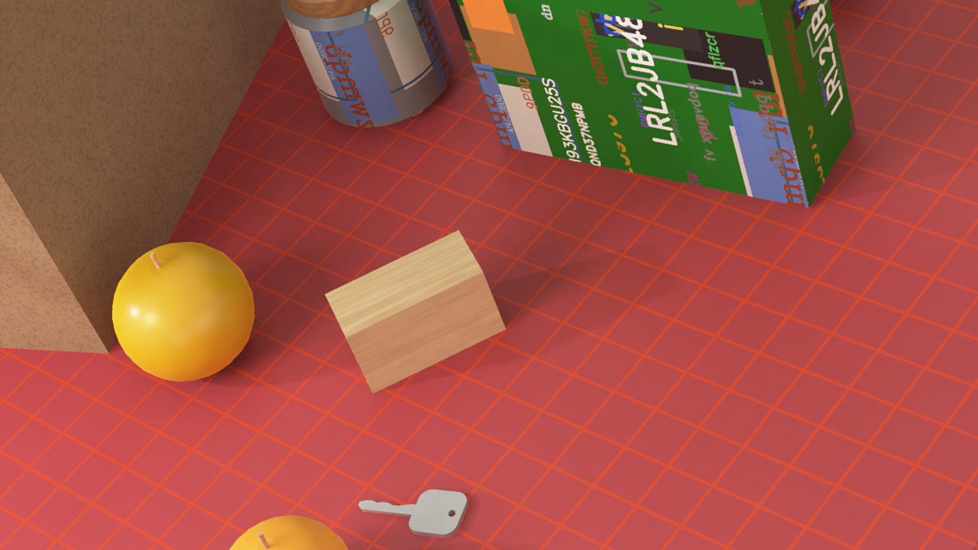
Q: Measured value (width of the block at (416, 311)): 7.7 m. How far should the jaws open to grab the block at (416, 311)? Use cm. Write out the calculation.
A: 7.7 m can't be right, so I'll go by the picture.
Depth: about 106.8 cm
Edge pixels: (349, 343), (485, 278)
Size in pixels = sqrt((485 - 349)^2 + (343 - 278)^2) = 151 px
Focal length: about 2110 px
Physical size = depth * size in pixels / focal length = 106.8 * 151 / 2110 = 7.6 cm
